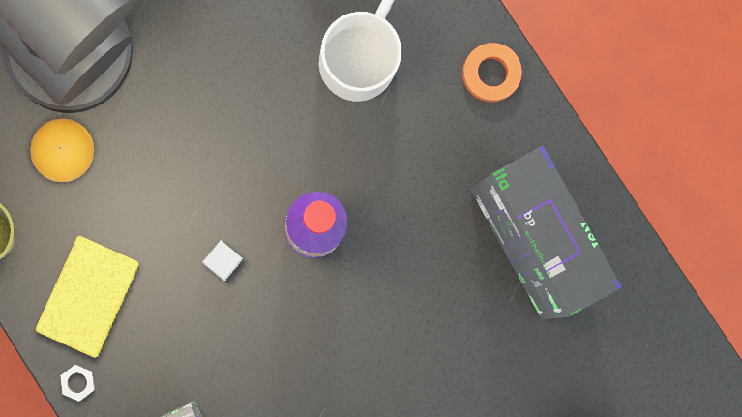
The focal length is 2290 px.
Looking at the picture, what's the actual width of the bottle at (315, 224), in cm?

6 cm

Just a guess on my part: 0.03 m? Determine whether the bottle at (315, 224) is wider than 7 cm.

No

